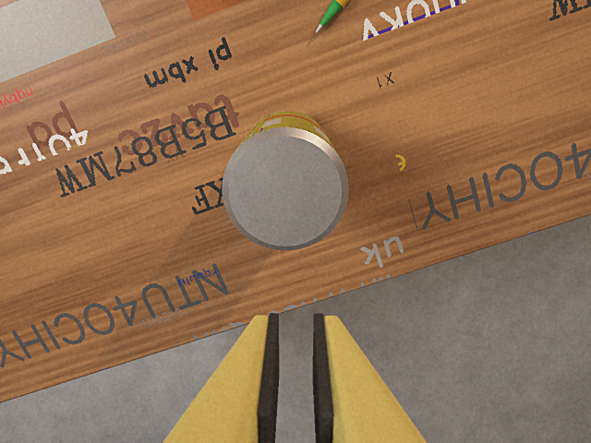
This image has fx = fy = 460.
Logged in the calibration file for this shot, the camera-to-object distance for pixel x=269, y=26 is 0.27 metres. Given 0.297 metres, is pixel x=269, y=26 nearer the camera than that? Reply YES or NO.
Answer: YES
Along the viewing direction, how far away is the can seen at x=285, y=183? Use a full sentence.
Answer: The camera sees the can seen at x=285, y=183 at a depth of 0.194 metres.
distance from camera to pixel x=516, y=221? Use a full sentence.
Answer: The range from the camera to pixel x=516, y=221 is 0.308 metres.
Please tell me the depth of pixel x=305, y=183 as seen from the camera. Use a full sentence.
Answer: Relative to the camera, pixel x=305, y=183 sits at a depth of 0.194 metres.
